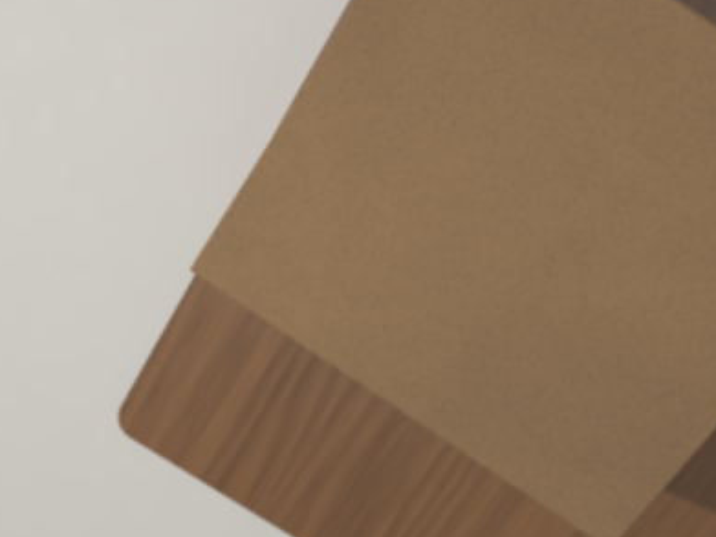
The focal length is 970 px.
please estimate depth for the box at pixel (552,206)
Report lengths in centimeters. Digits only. 23.7
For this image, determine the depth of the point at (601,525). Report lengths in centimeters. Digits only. 25.4
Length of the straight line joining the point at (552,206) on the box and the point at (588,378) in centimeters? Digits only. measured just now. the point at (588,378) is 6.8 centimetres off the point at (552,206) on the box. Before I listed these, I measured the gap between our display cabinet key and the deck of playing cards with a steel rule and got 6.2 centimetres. 6.8
